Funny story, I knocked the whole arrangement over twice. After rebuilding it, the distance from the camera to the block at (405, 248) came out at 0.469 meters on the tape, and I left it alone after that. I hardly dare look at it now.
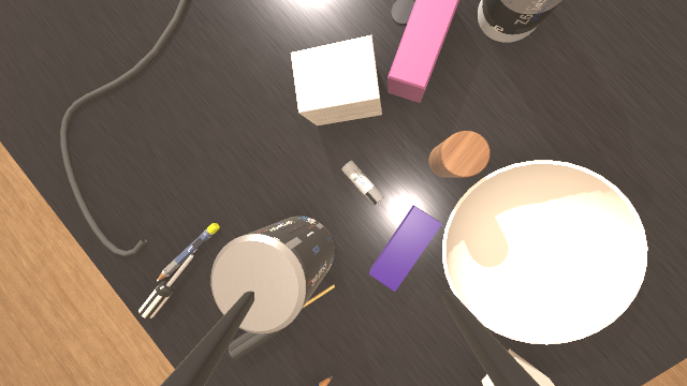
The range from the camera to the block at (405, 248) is 0.469 meters.
